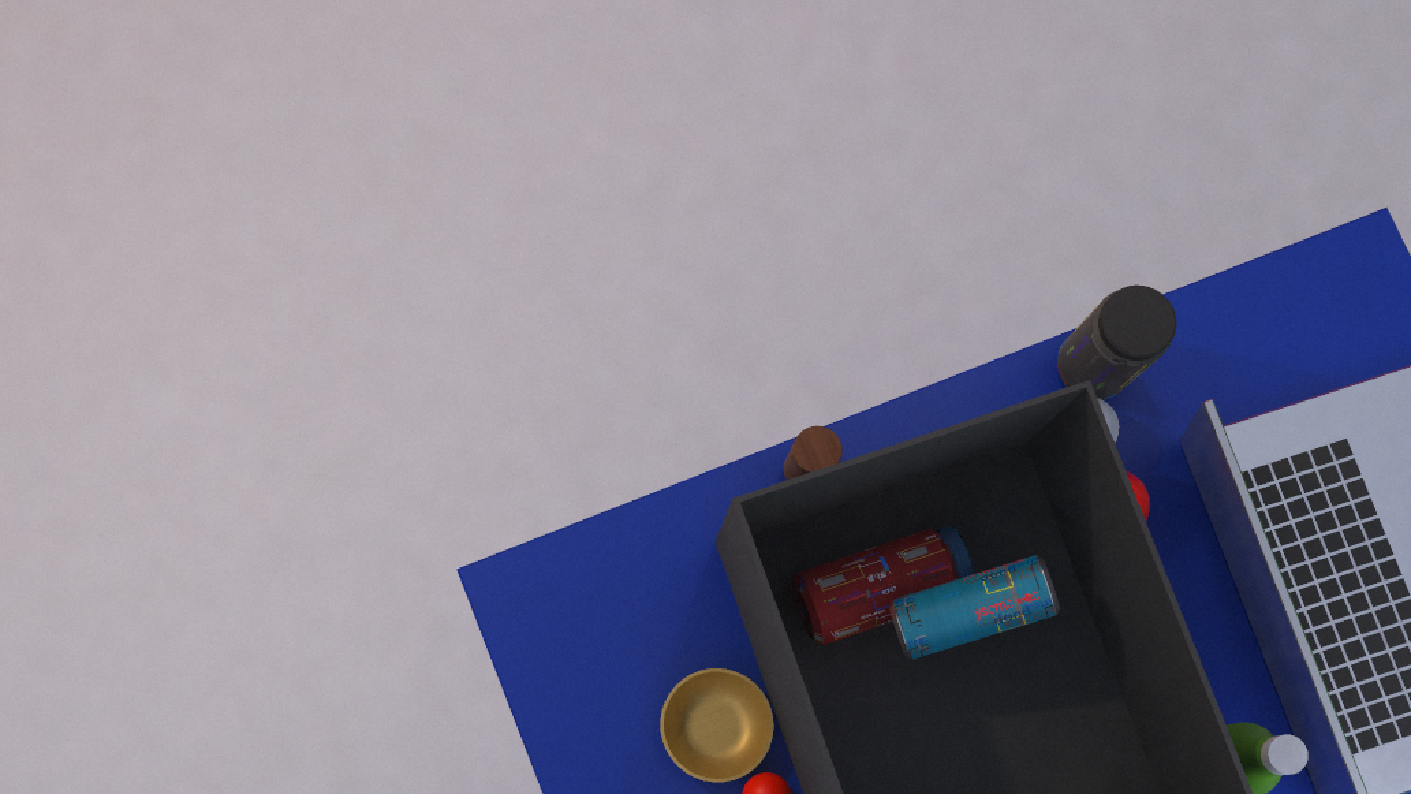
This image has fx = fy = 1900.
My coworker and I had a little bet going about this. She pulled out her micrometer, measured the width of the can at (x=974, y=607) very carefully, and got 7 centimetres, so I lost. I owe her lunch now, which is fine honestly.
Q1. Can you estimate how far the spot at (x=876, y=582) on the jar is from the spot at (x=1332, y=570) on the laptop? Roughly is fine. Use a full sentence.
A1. Taking depth into account, the spot at (x=1332, y=570) on the laptop and the spot at (x=876, y=582) on the jar are 56 centimetres apart.

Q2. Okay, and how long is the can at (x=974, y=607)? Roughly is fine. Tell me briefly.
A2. Along its longest axis, the can at (x=974, y=607) measures 18 centimetres.

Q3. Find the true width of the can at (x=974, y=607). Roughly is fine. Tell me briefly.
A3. The can at (x=974, y=607) has a width of 7 centimetres.

